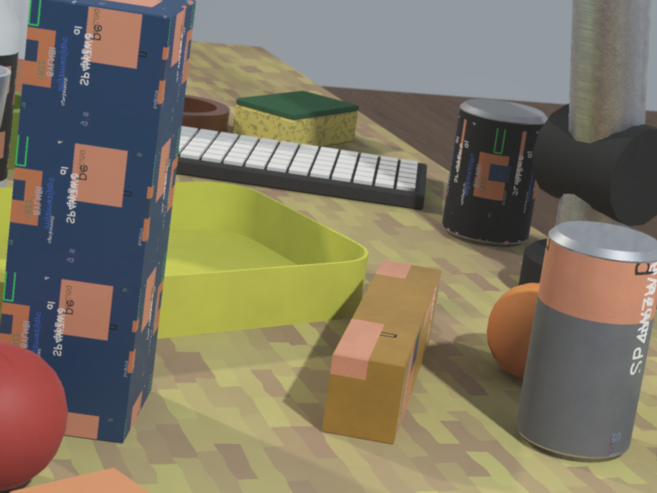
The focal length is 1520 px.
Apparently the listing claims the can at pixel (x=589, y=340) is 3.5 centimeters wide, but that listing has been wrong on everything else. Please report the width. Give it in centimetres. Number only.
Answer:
6.5
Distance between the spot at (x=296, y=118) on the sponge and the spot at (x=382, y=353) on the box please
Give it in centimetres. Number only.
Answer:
66.5
